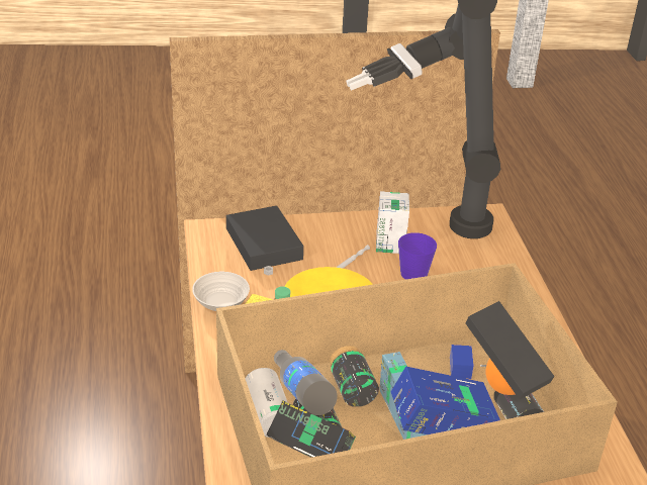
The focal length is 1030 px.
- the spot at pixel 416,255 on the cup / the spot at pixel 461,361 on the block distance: 0.29 meters
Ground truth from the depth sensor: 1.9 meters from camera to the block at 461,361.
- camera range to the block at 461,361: 1.9 meters
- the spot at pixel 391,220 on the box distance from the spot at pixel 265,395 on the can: 0.57 meters
